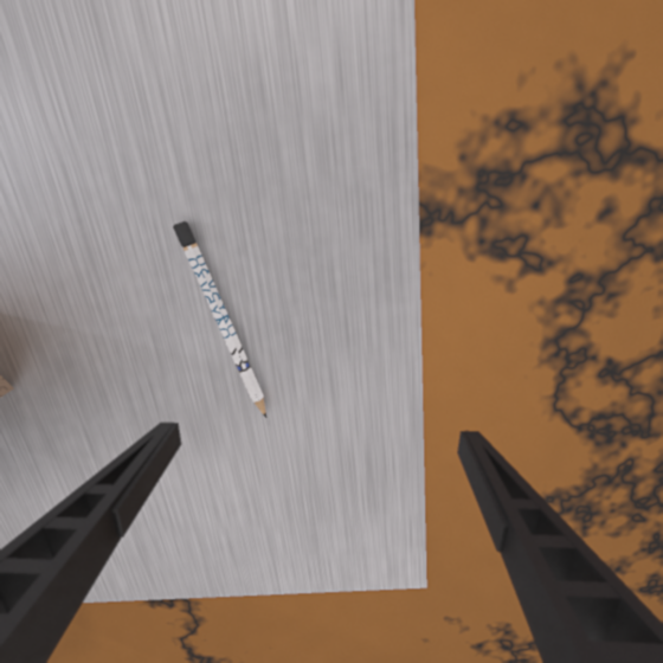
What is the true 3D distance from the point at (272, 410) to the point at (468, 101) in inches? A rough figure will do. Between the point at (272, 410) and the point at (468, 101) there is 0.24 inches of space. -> 0.24 inches can't be right. It looks like about 7 inches.
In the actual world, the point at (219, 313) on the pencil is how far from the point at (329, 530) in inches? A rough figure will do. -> 7 inches
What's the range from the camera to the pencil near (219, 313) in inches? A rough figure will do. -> 8 inches
